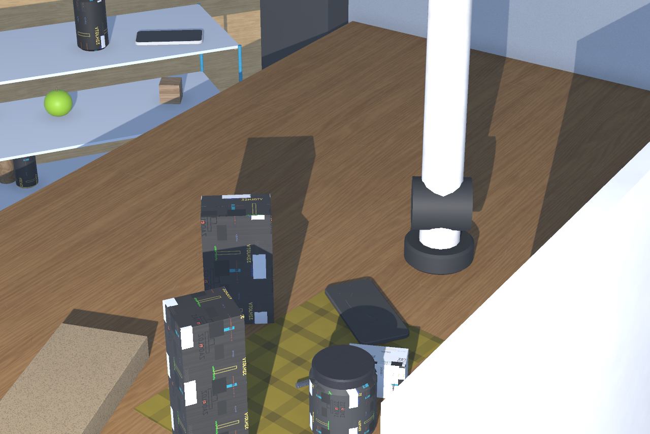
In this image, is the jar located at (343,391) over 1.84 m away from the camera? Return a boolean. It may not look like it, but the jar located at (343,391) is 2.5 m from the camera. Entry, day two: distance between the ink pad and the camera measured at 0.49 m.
True.

